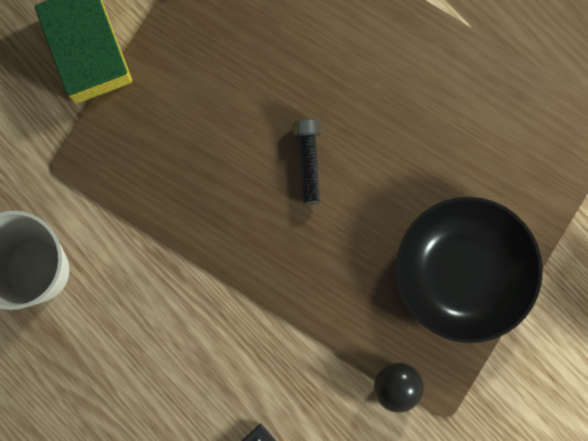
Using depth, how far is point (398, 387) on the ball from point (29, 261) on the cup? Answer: 34 centimeters
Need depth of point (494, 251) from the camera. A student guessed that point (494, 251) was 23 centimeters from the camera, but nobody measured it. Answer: 112 centimeters
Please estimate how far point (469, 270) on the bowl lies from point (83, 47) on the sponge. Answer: 39 centimeters
